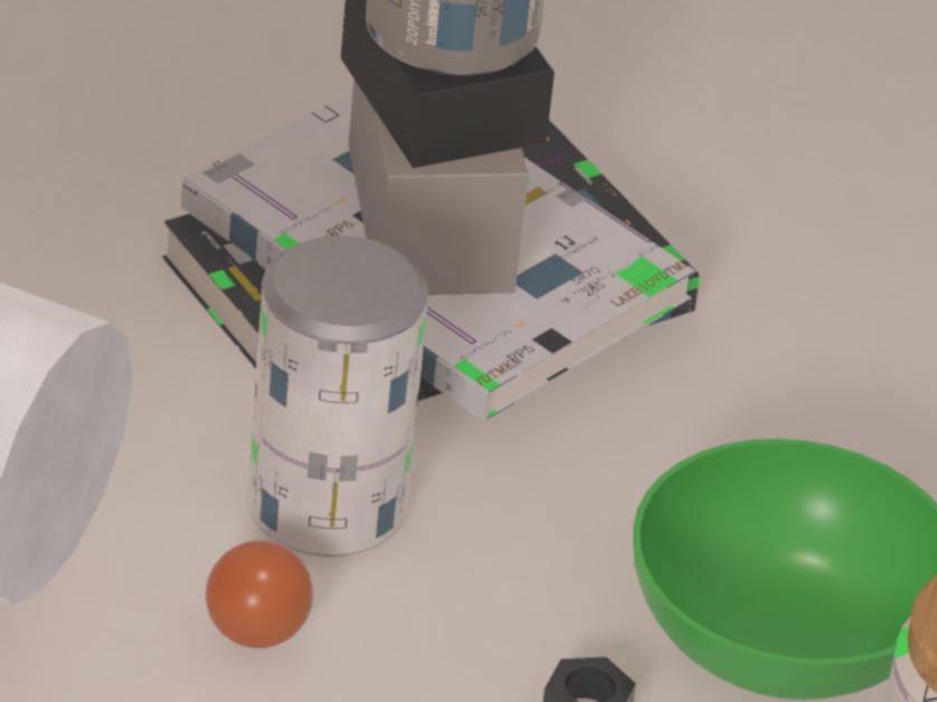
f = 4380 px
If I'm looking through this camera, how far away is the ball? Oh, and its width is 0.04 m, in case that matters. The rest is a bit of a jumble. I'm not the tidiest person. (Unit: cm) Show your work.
Physical size ≈ 4.0 cm, as given
Edges: (221, 632), (297, 556)
Size in pixels = sqrt((297 - 221)^2 + (632 - 556)^2) = 107 px
Depth = focal length * physical size / size in pixels = 4380 * 4.0 / 107 = 163.7 cm
